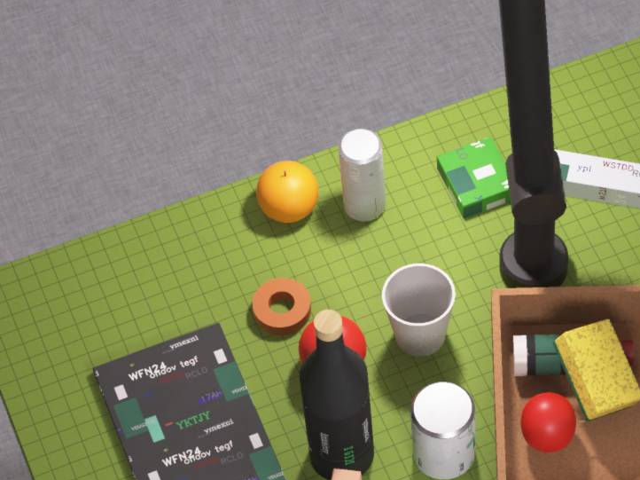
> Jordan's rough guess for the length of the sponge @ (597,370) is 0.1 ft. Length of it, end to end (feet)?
0.3
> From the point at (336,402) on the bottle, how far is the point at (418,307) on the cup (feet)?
1
